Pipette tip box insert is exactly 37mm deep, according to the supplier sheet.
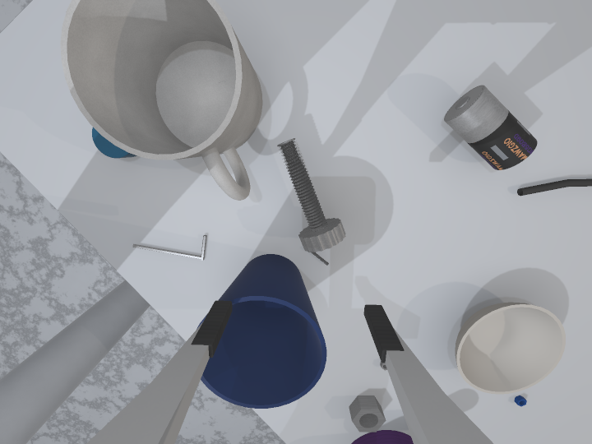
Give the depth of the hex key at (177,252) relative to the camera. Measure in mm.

256

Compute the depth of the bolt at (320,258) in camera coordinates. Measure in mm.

258

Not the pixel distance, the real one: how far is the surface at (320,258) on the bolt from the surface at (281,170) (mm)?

89

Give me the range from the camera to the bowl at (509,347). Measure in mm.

286

